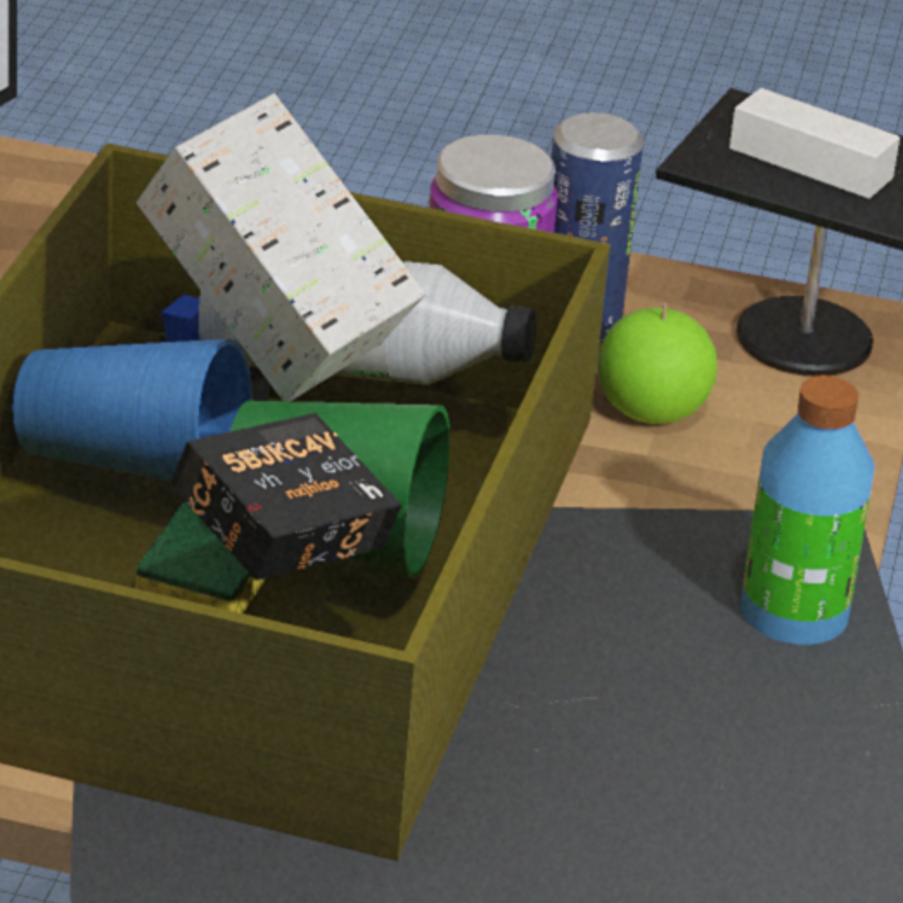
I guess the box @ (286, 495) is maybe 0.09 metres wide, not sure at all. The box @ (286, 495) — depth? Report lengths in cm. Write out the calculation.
Physical span ≈ 9.0 cm
Edges: (200, 516), (369, 472)
Apparent span = √((369 − 200)² + (516 − 472)²) = 175 px
Focal length ≈ 3230 px
Distance from the camera = focal length × physical span ÷ apparent span = 3230 × 9.0 ÷ 175 = 166.1 cm
